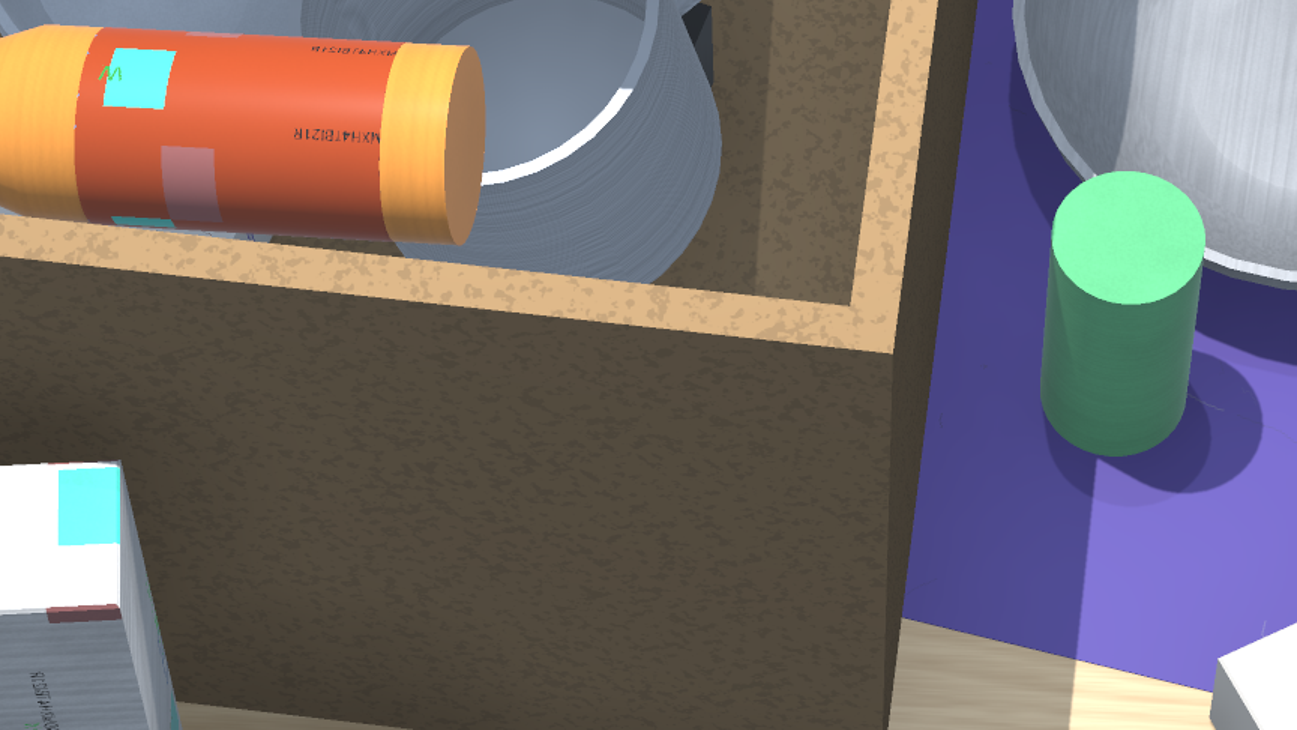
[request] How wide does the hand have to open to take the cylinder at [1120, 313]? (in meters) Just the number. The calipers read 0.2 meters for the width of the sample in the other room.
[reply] 0.04
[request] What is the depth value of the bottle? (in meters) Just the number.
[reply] 1.25
